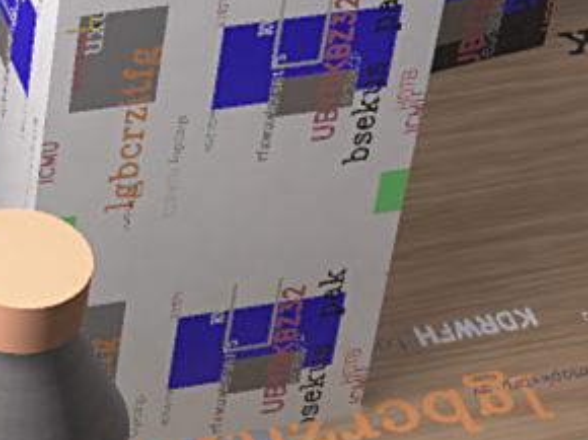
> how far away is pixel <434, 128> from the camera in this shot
I'd estimate 1.053 m.
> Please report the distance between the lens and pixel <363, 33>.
I'd estimate 0.869 m.
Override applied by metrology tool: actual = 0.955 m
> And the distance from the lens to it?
No need to estimate: it's 0.955 m.
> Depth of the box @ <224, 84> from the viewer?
0.95 m from the camera.
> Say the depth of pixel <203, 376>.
1.024 m.
